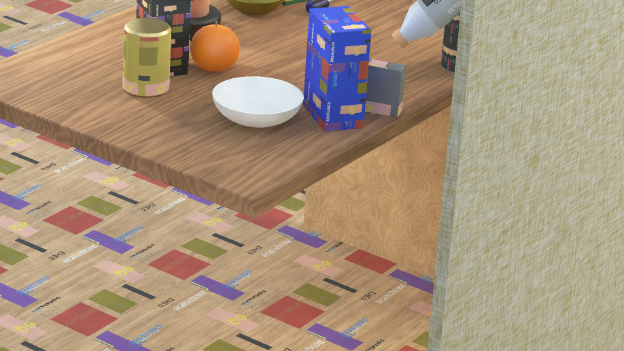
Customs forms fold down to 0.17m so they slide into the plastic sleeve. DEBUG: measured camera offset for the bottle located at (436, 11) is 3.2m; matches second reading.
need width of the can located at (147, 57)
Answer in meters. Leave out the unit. 0.07
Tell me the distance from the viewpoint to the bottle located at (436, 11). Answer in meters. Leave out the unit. 3.2
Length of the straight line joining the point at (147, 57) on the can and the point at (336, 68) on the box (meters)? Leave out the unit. 0.31
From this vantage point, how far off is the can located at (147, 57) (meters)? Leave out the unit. 3.16
